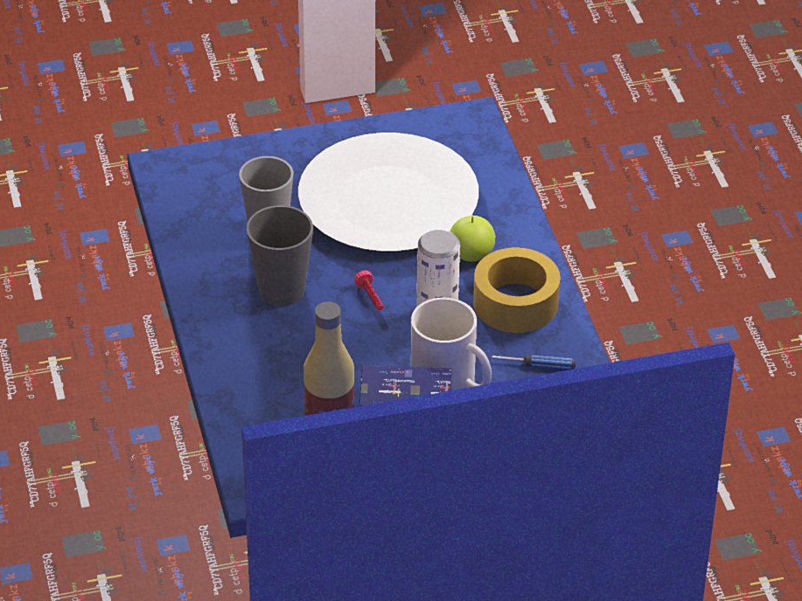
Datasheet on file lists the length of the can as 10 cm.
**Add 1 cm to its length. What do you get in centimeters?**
11

